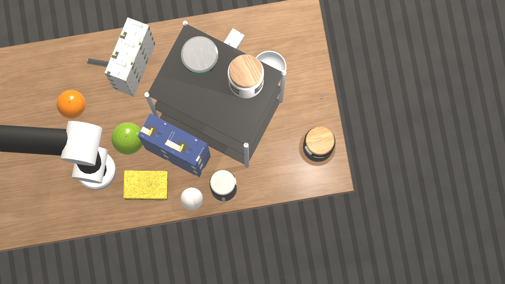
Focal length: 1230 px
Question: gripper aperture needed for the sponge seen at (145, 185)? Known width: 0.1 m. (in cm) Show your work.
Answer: True size = 10.0 cm (your figure)
So the width is 10.0 cm.
